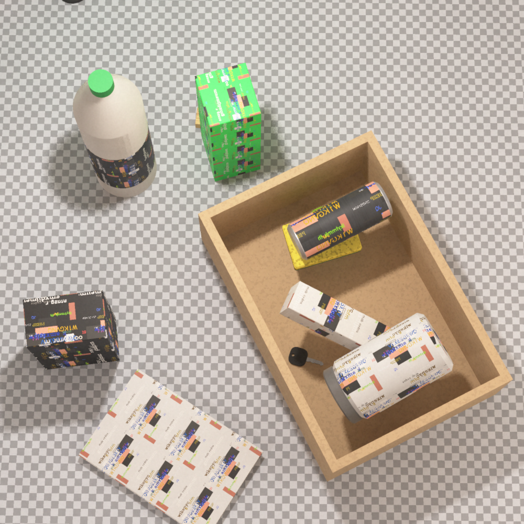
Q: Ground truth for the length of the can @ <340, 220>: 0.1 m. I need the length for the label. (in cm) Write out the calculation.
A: Actual span = 10.0 cm, as given
So the length is 10.0 cm.
